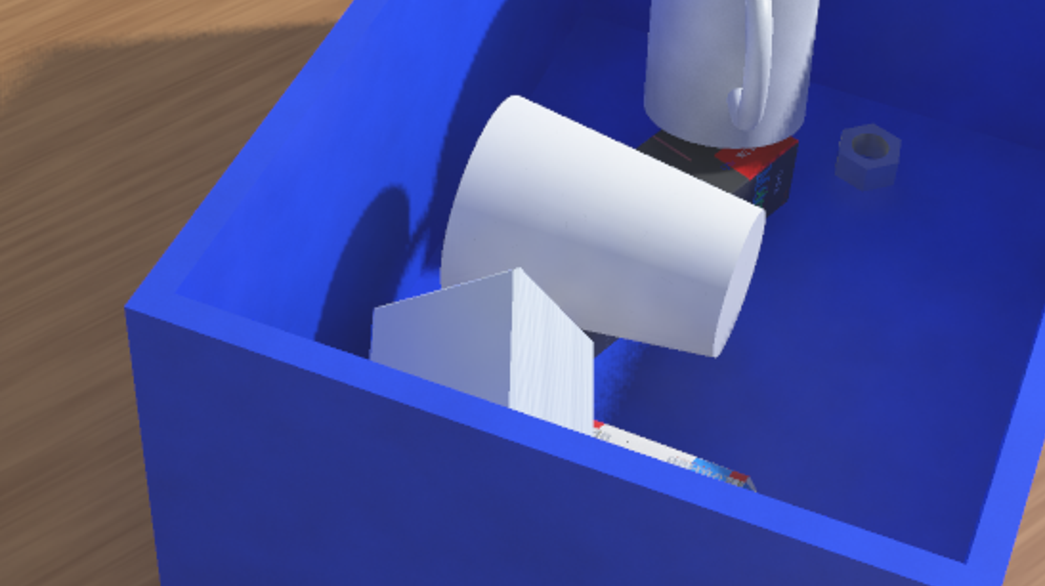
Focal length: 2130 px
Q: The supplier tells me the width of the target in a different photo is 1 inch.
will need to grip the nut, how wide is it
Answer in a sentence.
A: The physical width of the nut comes out to 1 inch.
